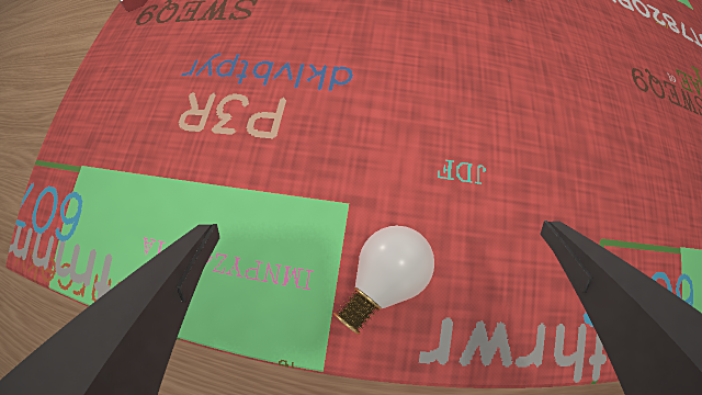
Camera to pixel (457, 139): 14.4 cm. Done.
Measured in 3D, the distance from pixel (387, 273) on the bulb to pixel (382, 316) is 2.7 cm.
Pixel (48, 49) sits 85.6 cm from the camera.
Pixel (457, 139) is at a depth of 14.4 cm.
